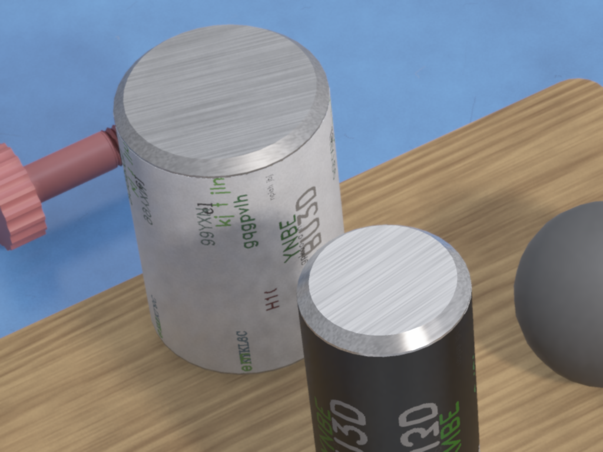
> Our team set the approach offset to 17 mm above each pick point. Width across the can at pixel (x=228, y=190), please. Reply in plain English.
Measured across, the can at pixel (x=228, y=190) comes to 73 mm.
